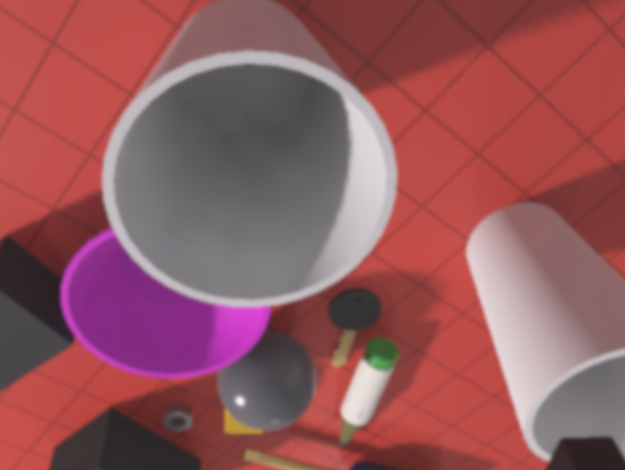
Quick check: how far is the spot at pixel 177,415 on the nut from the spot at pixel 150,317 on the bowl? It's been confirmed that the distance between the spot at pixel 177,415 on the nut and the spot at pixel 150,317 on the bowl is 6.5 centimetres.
6.5 centimetres
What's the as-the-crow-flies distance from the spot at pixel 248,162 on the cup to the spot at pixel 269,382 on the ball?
9.2 centimetres
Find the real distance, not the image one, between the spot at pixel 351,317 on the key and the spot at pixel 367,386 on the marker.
3.6 centimetres
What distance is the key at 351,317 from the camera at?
28.3 centimetres
